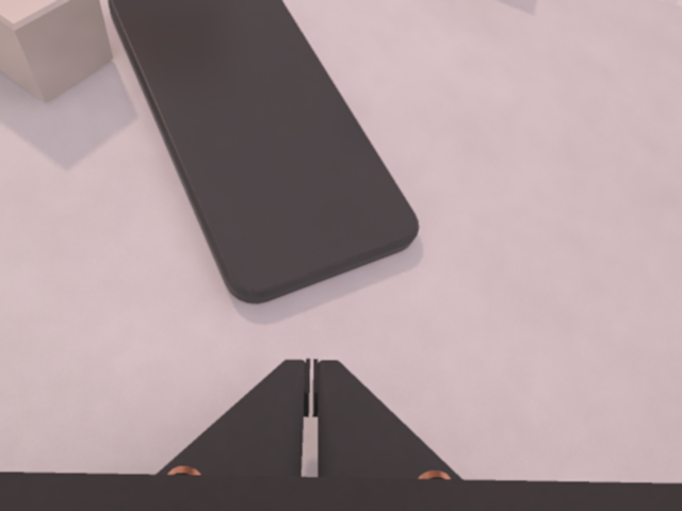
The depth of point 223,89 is 18.3 cm.
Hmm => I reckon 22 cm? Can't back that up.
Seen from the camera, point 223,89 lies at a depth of 18.3 cm.
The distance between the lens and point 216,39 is 19.4 cm.
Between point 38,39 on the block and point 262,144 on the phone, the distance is 7.9 cm.
